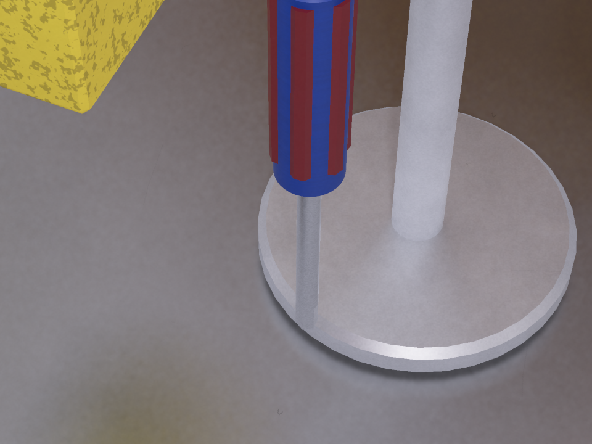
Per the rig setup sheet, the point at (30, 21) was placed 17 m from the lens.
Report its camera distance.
Roughly 17.2 in. The 17 m figure must have the wrong number or unit.

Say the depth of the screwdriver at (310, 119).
The depth is 13.7 in.

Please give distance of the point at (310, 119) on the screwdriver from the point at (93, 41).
4.8 in

